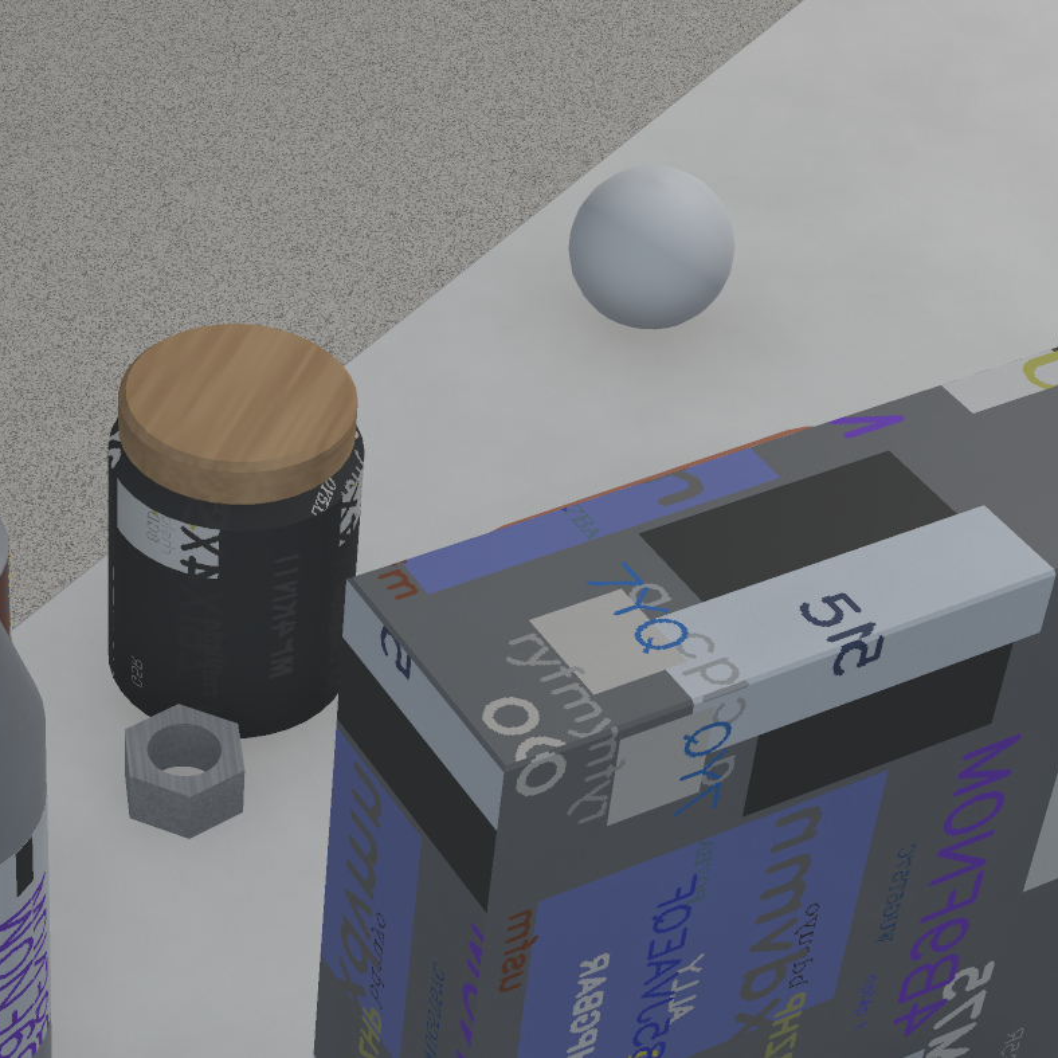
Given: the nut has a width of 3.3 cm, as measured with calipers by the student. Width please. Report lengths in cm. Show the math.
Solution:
True size = 3.3 cm (from the question)
No estimate is needed, so the answer is 3.3 cm.
